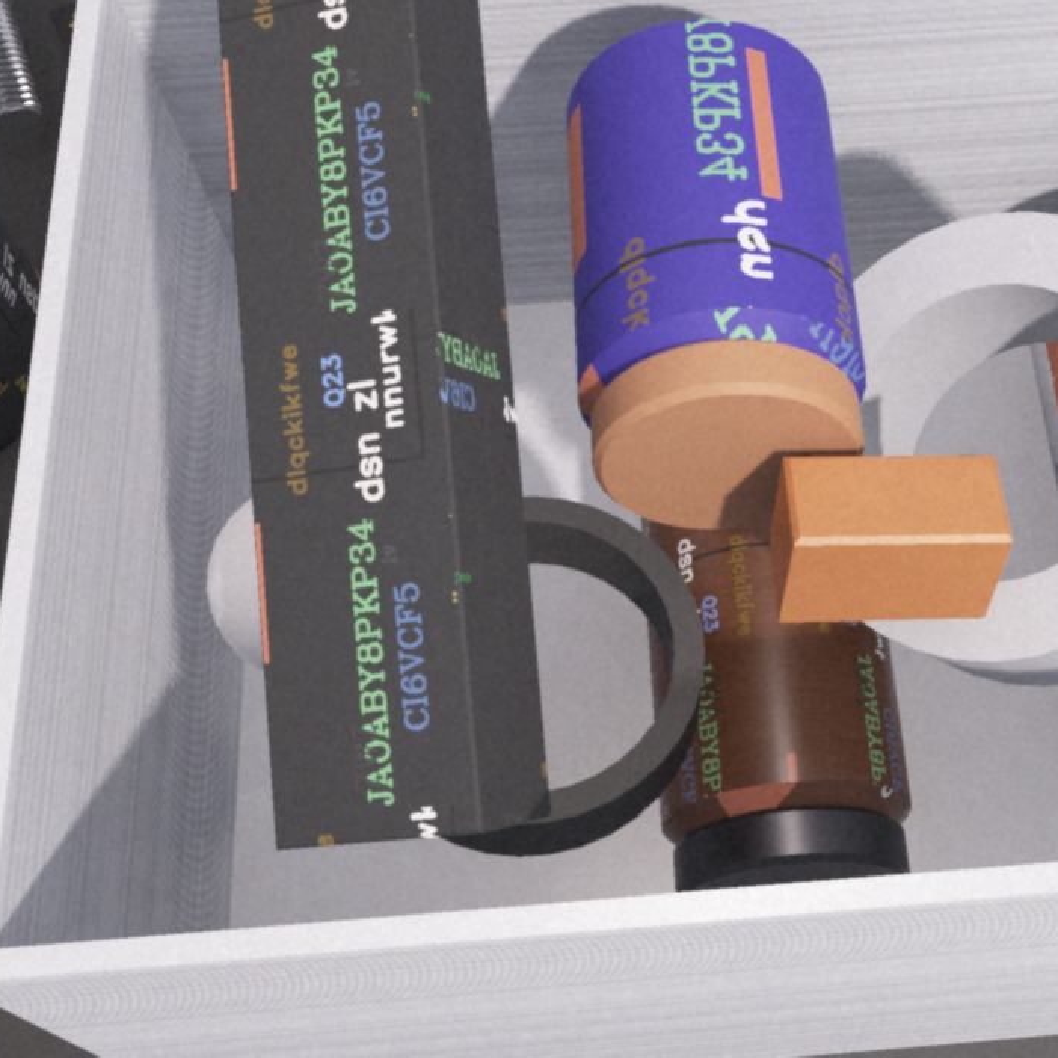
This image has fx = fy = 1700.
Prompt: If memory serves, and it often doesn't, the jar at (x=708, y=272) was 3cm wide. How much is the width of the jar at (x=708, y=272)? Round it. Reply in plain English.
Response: It measures about 7cm.

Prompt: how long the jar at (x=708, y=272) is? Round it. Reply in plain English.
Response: 13cm or so.

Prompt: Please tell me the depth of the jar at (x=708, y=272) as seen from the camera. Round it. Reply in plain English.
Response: Roughly 38cm.

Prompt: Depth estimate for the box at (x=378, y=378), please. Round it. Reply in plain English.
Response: Approximately 35cm.

